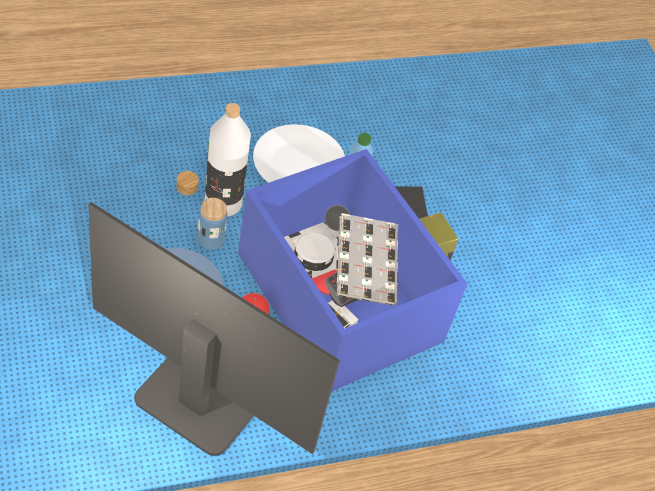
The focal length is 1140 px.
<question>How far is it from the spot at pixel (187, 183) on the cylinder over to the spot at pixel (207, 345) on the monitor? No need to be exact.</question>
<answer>0.6 m</answer>
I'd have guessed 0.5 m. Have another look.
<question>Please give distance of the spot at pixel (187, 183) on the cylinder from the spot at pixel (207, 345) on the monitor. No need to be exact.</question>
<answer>0.6 m</answer>
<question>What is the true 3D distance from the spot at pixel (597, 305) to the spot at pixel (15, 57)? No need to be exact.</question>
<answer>2.5 m</answer>
